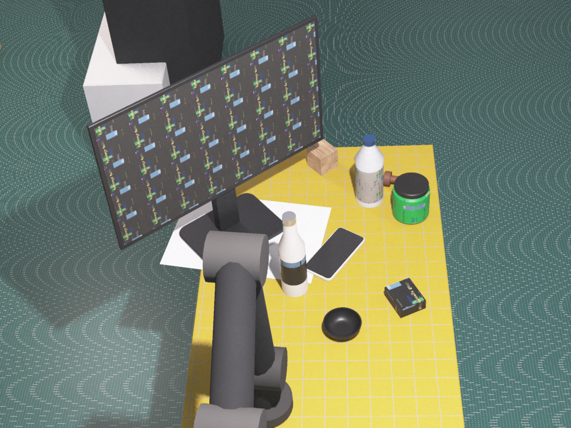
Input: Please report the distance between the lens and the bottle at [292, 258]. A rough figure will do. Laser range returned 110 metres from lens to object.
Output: Roughly 2.1 metres. The 110 metres figure must have the wrong number or unit.
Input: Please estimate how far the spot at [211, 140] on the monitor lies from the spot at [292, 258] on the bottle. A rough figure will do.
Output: 0.3 metres
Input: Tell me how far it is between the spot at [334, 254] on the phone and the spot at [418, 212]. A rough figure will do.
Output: 0.2 metres
